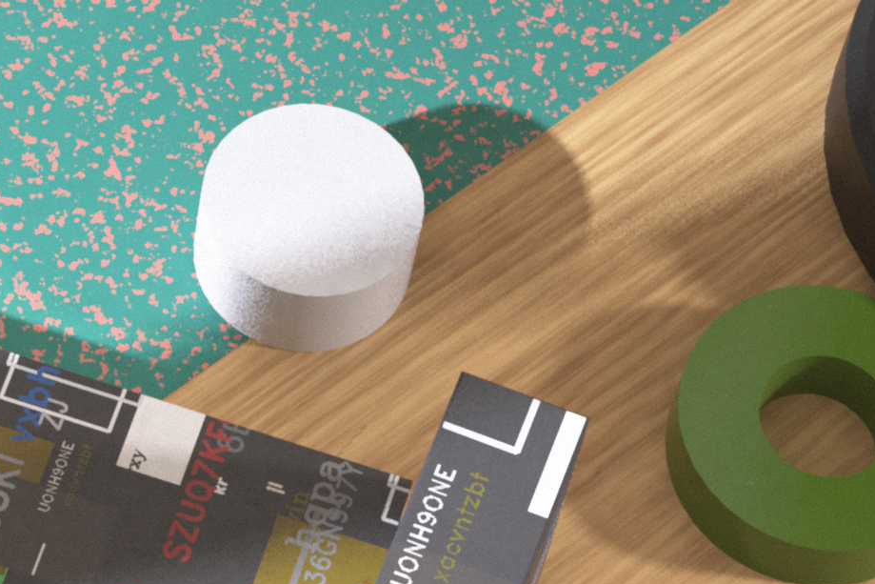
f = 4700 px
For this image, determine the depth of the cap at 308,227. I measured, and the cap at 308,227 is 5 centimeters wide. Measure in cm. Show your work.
Real span ≈ 5.0 cm (as stated)
Edge pixels: (199, 208), (416, 247)
Apparent span = √((416 − 199)² + (247 − 208)²) = 220 px
Depth = focal length × real span ÷ apparent span = 4700 × 5.0 ÷ 220 = 106.8 cm
